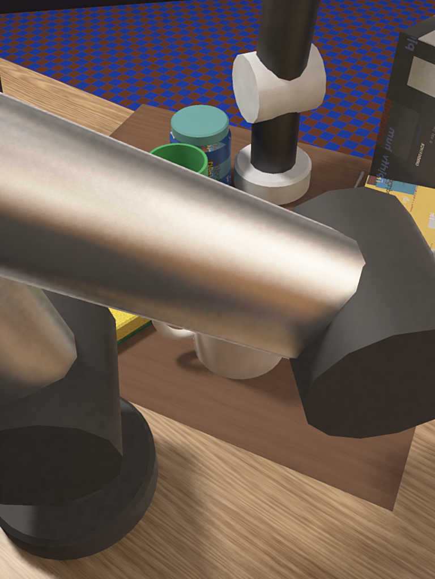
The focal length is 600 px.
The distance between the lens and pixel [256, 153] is 69.9 centimetres.
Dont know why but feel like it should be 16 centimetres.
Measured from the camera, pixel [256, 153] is 69.9 centimetres away.
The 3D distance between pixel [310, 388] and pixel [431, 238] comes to 34.1 centimetres.
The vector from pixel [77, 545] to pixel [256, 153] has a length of 46 centimetres.
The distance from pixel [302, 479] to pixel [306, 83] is 39.6 centimetres.
